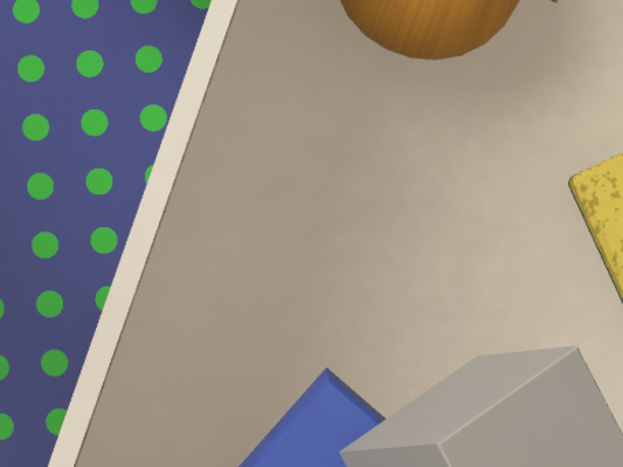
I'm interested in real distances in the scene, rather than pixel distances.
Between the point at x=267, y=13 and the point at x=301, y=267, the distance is 0.07 m.
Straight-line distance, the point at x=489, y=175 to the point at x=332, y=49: 0.06 m.
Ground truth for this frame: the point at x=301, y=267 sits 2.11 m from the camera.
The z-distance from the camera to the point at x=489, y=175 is 2.11 m.
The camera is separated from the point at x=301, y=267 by 2.11 m.
